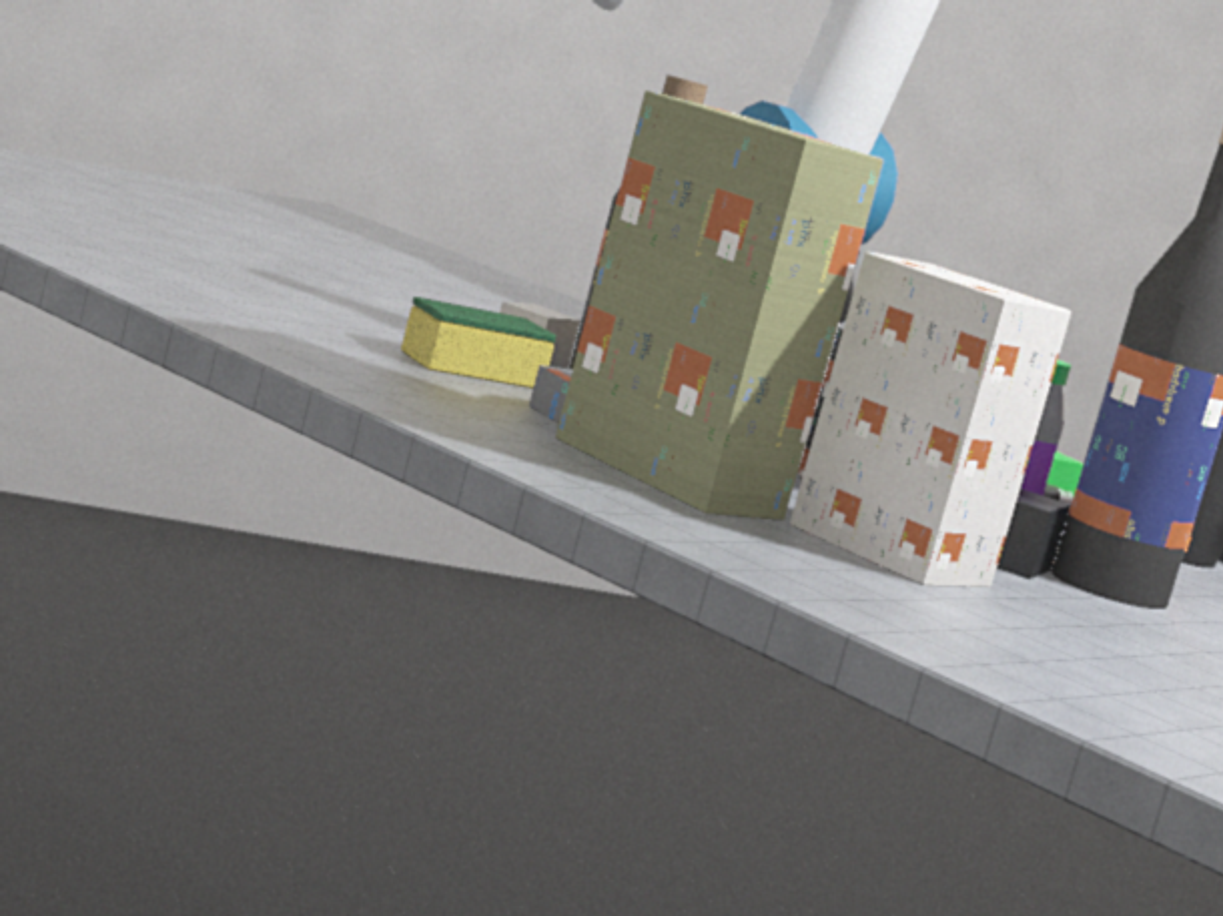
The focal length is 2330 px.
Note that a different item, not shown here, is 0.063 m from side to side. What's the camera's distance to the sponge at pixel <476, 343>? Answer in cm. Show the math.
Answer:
Real span: about 4.8 cm
Edge pixels: (471, 378), (484, 309)
Span in pixels = sqrt((484 - 471)^2 + (378 - 309)^2) = 70 px
Distance from the camera = focal length * real span / span in pixels = 2330 * 4.8 / 70 = 159.8 cm
